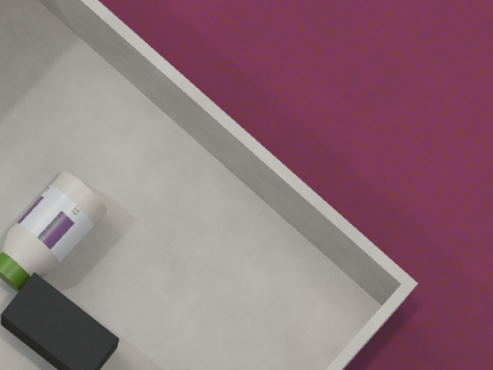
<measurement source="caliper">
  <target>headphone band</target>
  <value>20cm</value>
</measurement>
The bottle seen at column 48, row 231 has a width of 4cm.
